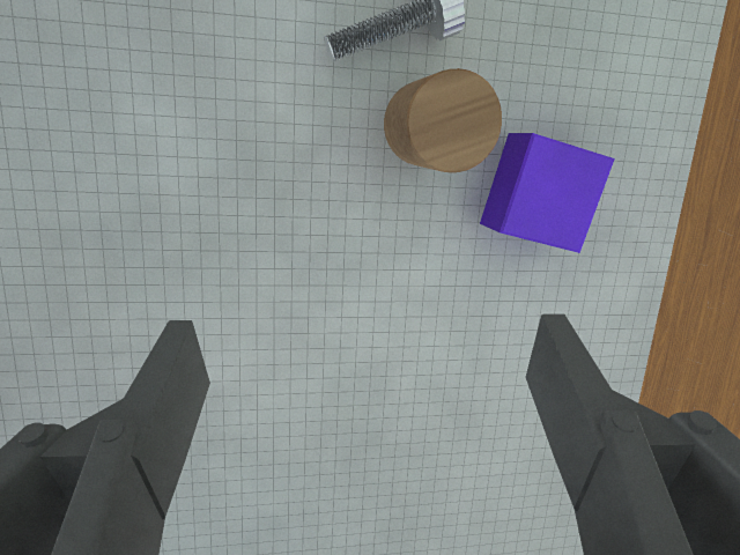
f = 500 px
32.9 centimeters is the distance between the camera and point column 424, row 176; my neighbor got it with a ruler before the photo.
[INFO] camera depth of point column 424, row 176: 32.9 centimeters
